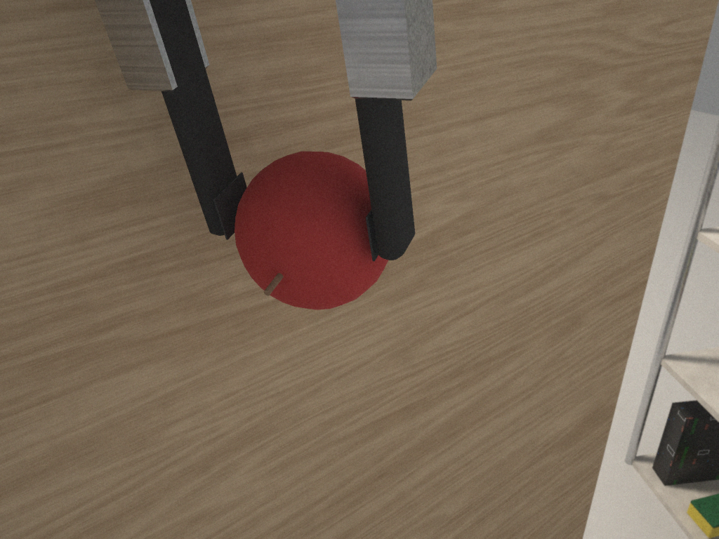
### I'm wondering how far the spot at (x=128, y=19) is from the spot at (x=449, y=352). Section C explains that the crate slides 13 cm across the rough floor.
I'd say 33 cm.

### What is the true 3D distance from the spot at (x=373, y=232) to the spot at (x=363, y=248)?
Estimated: 1 cm.

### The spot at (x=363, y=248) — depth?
Depth: 23 cm.

